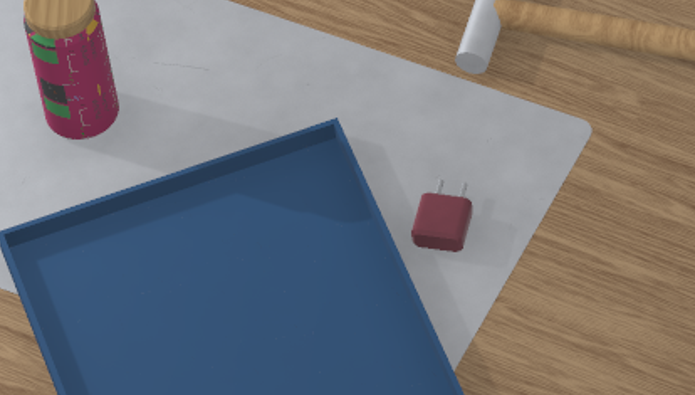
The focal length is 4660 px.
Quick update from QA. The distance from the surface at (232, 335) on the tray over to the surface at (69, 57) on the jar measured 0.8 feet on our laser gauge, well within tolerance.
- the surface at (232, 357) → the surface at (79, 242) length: 0.5 feet.
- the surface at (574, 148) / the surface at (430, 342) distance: 0.7 feet.
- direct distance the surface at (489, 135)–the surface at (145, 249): 0.9 feet.
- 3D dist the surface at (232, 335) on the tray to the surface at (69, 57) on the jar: 0.8 feet.
